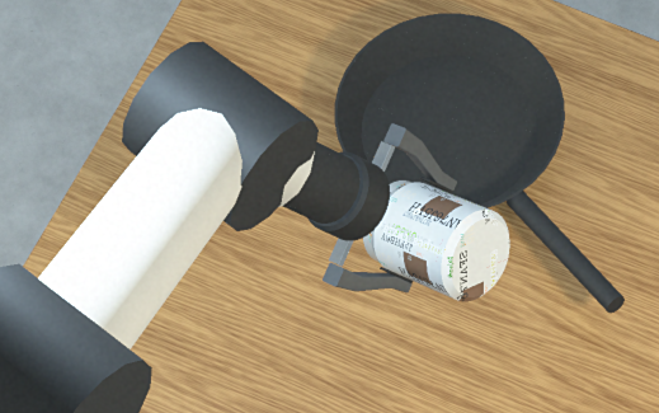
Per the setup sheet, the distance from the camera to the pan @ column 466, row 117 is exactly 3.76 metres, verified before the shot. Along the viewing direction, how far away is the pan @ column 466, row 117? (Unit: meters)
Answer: Using the given value, 3.76 metres.
